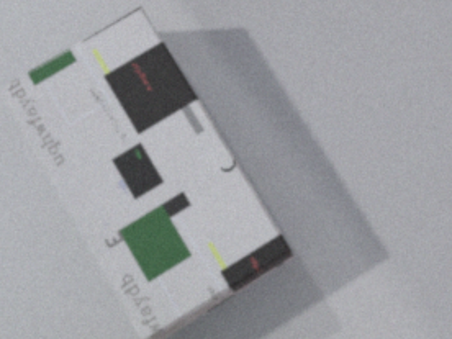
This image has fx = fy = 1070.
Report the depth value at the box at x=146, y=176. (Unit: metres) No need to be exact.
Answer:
0.27 m.
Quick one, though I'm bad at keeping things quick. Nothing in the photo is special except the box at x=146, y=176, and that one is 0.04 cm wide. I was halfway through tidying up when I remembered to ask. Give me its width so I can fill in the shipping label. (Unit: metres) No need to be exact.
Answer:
About 0.04 m, going by the photo. Is 0.04 cm a typo?
